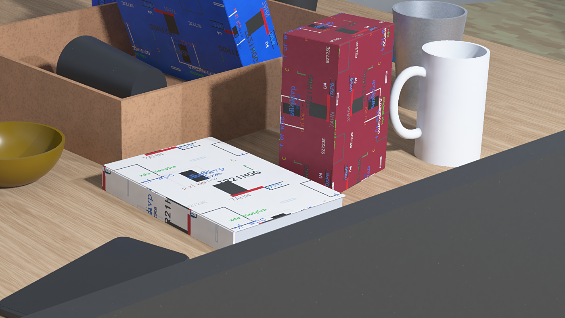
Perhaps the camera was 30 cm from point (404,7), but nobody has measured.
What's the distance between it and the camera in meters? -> About 1.51 meters.
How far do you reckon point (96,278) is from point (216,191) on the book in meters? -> About 0.175 meters.
